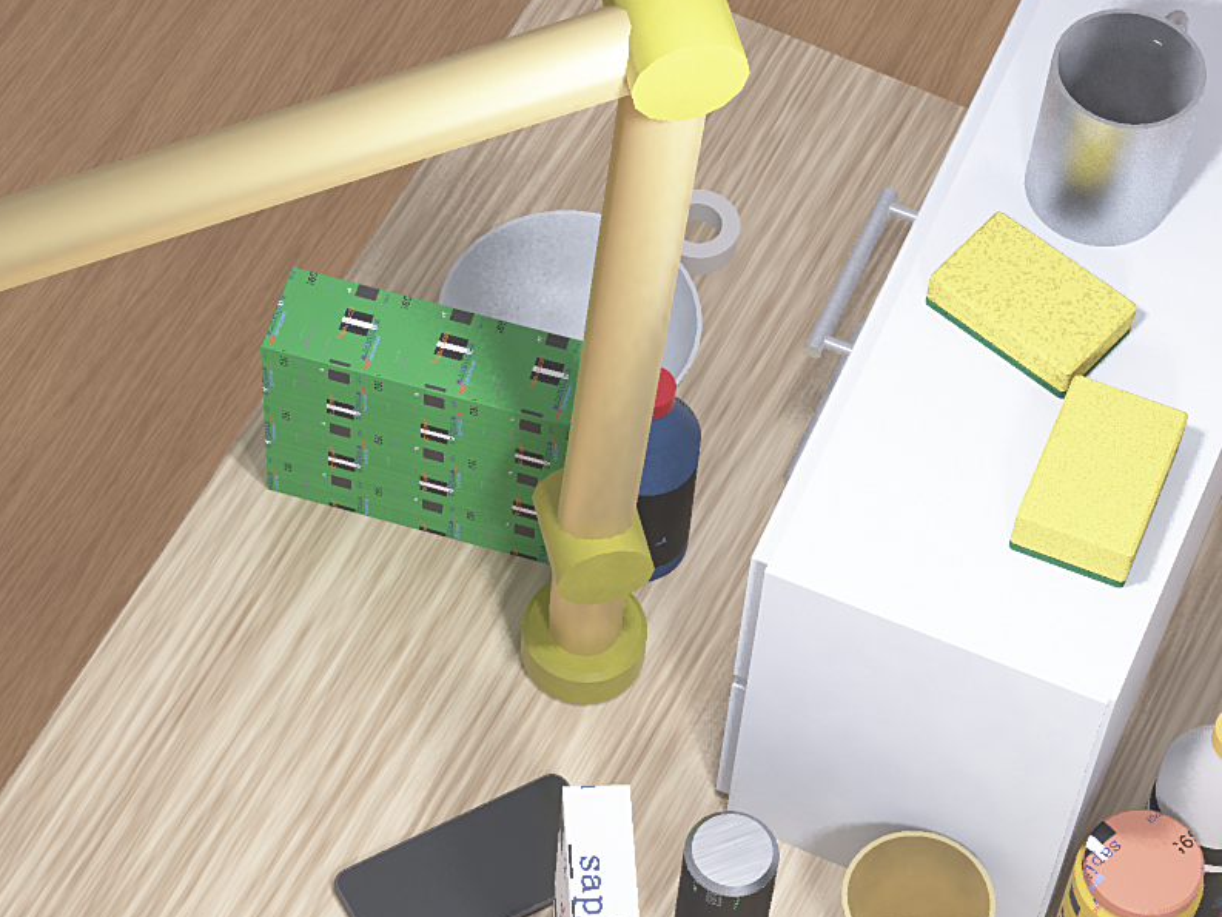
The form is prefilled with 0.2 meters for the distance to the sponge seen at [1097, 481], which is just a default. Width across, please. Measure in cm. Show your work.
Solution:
Depth ≈ 203.8 cm
Endpoints: (1040, 457), (1155, 503)
Size in pixels = √((1155 − 1040)² + (503 − 457)²) = 124 px
Focal length ≈ 3850 px
Real size = depth × size in pixels / focal length = 203.8 × 124 / 3850 = 6.6 cm
